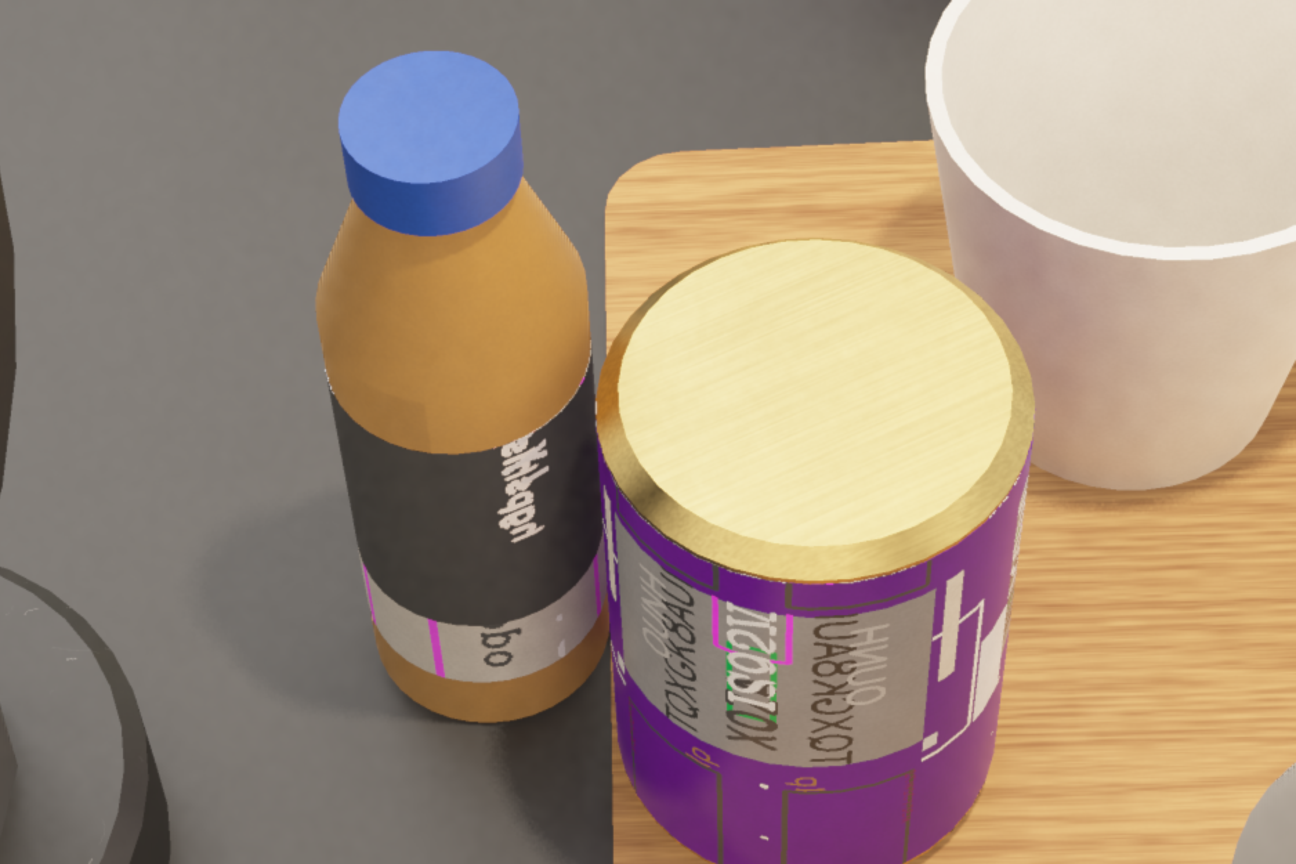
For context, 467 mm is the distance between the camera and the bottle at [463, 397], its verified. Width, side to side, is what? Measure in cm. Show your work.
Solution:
Distance from the camera = 46.7 cm (as stated)
Edges: (331, 398), (593, 374)
Apparent size = sqrt((593 - 331)^2 + (398 - 374)^2) = 263 px
Focal length: about 2980 px
Physical size = distance from the camera * apparent size / focal length = 46.7 * 263 / 2980 = 4.1 cm
